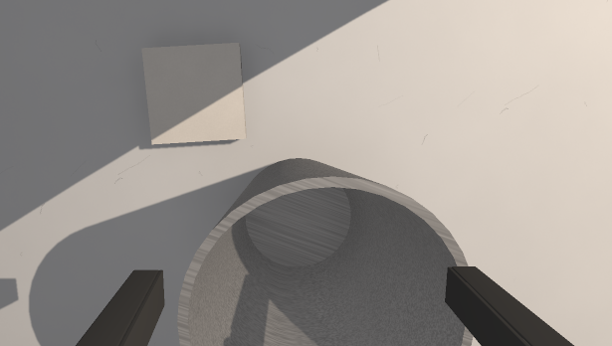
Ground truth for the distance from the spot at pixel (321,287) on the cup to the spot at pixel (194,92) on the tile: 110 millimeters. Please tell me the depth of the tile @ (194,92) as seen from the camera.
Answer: 185 millimeters
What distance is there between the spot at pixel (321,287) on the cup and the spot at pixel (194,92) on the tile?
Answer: 110 millimeters
